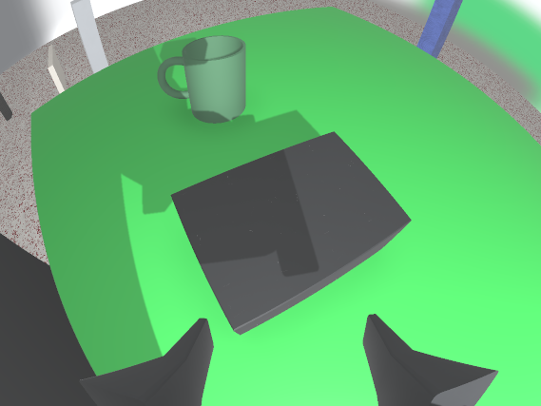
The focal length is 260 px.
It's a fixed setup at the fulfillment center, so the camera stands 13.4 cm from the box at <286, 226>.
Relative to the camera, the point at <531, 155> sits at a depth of 27.4 cm.
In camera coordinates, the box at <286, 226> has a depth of 13.4 cm.
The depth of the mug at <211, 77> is 19.6 cm.
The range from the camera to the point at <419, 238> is 18.6 cm.
